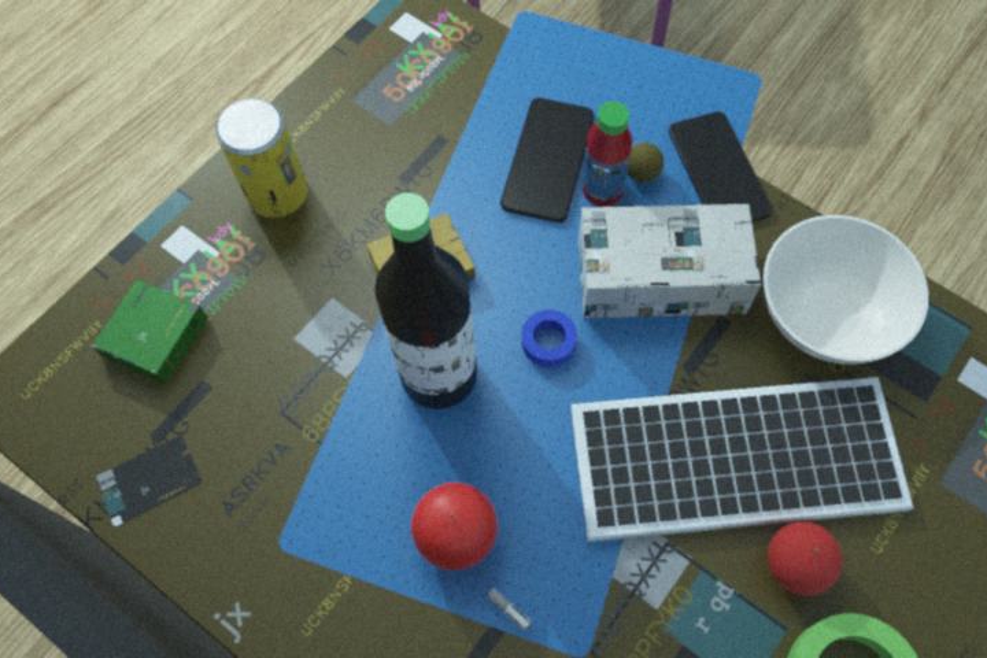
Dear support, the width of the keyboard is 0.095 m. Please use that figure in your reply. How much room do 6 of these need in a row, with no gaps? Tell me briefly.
Going by the figure you gave, it's 0.57 m.
